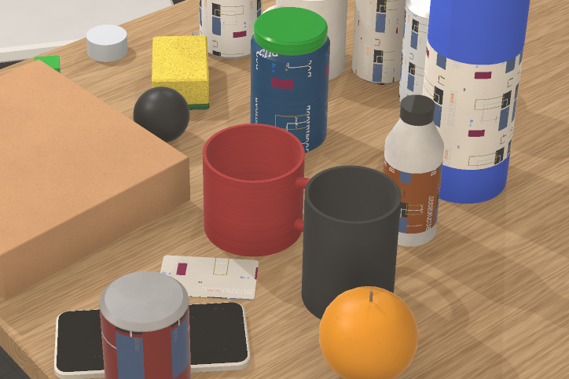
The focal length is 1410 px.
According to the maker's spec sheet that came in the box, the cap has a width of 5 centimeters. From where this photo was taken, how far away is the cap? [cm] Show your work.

Actual span = 5.0 cm, as given
Edges: (86, 43), (126, 43)
Span in pixels = 126 − 86 = 40 px
Depth = focal length × actual span ÷ span in pixels = 1410 × 5.0 ÷ 40 = 176.2 cm
